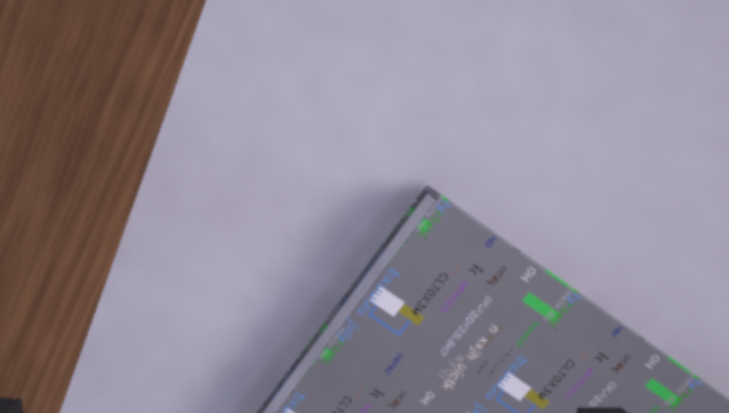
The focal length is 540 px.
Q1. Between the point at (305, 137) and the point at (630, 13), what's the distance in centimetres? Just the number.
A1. 12.5

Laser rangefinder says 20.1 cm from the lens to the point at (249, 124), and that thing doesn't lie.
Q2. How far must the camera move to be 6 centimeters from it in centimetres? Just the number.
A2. 14.1

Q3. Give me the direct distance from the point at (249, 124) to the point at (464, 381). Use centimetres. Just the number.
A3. 12.5

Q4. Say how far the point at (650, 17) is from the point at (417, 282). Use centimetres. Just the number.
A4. 12.8

